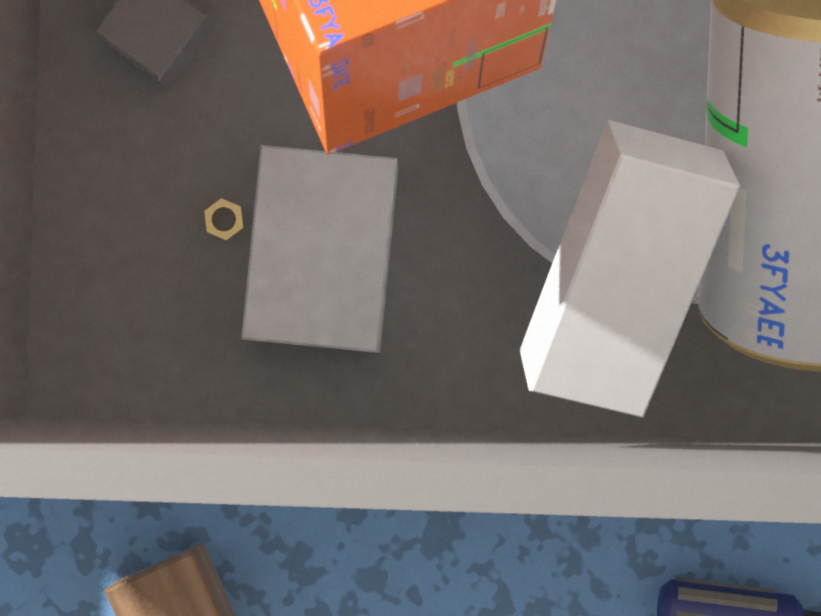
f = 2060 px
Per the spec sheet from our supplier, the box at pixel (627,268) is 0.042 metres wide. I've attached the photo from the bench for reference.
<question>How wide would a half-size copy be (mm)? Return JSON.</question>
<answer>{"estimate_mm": 21}</answer>
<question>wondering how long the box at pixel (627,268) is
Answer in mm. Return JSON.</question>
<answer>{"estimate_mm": 83}</answer>
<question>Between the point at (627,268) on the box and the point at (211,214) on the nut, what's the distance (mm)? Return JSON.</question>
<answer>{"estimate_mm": 187}</answer>
